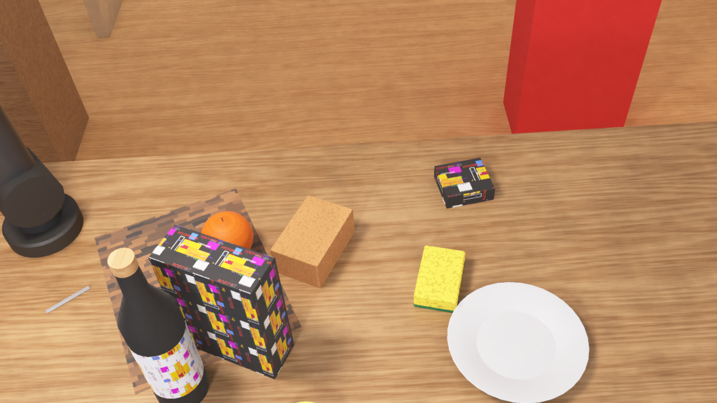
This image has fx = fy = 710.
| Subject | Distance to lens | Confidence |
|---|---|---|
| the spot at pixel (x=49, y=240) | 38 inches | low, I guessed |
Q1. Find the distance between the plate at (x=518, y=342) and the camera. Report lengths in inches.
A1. 40.8

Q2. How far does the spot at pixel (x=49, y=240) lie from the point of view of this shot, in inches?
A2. 46.3

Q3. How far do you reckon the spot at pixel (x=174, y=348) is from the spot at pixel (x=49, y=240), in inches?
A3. 16.5

